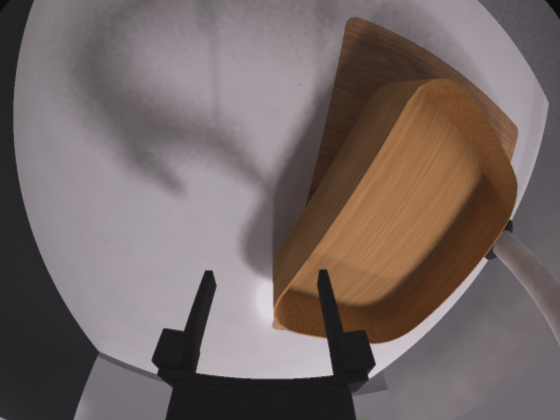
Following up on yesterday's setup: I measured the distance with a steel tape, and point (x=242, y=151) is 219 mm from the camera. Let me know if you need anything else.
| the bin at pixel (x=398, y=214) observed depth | 257 mm. |
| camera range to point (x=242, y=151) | 219 mm. |
